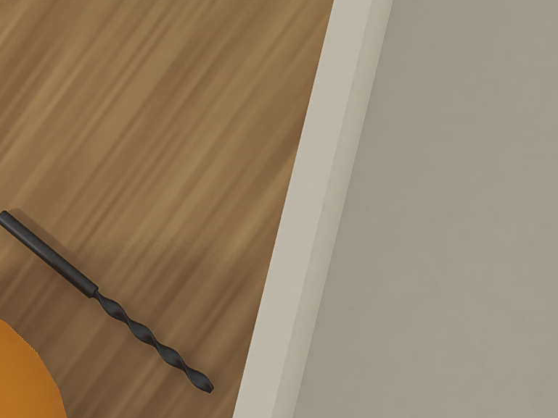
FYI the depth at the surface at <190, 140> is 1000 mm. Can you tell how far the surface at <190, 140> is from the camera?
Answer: 1000 mm
